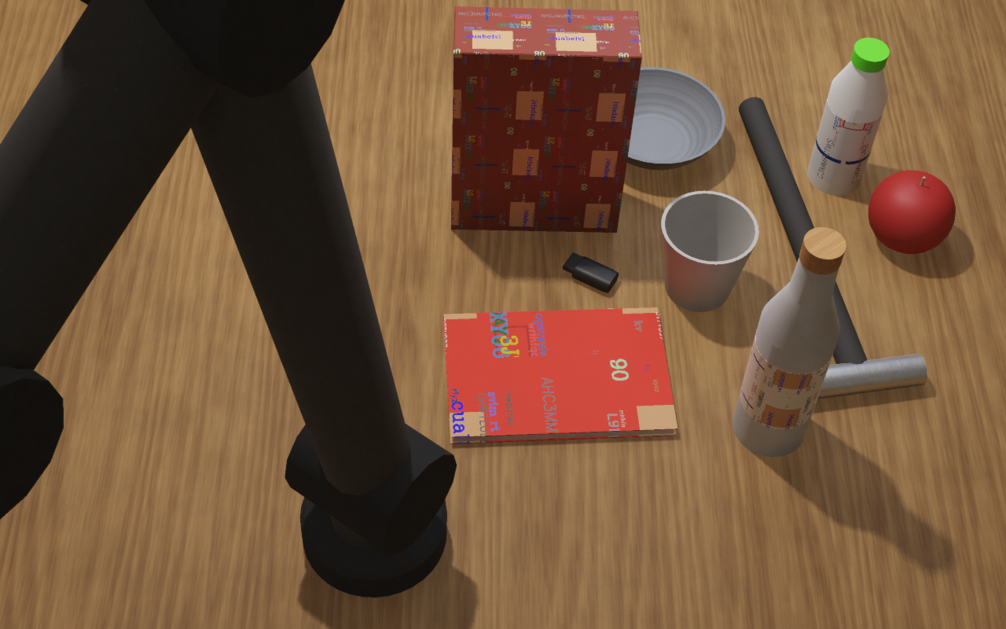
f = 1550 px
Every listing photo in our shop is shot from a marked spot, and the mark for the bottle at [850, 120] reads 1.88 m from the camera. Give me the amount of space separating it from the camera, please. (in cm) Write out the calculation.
Depth: about 188.0 cm, as given
Answer: 188.0 cm
